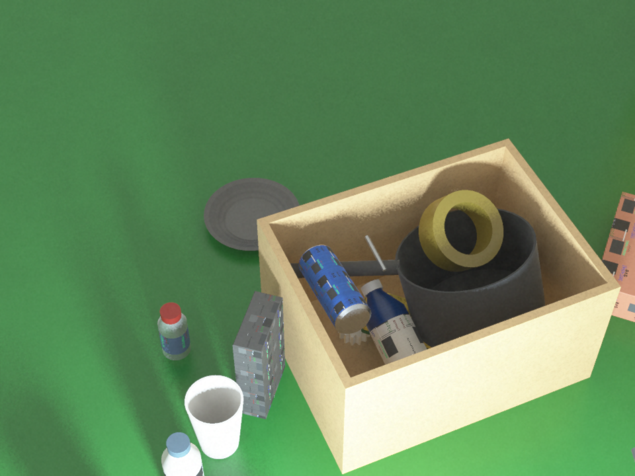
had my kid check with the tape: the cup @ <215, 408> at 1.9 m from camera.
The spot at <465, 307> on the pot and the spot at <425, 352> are 0.15 m apart.
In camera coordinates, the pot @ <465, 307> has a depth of 1.83 m.
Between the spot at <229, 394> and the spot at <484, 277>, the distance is 0.52 m.
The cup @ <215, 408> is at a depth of 1.9 m.
